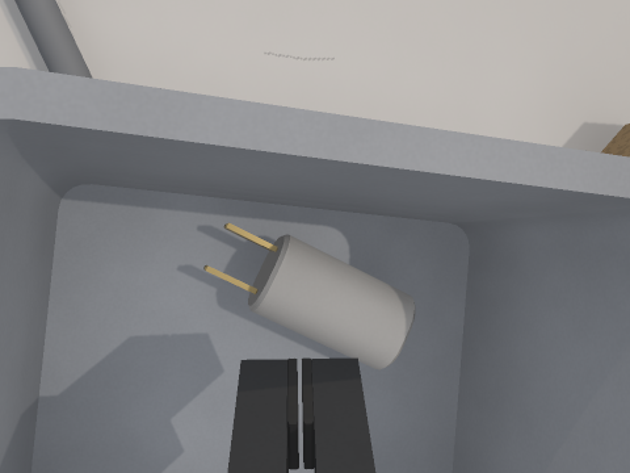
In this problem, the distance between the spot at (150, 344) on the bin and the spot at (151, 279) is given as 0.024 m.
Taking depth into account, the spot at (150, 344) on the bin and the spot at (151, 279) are 0.024 m apart.
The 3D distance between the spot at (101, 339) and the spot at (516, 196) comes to 0.147 m.
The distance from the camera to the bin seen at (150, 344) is 0.205 m.
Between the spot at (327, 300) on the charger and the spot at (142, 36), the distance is 0.12 m.
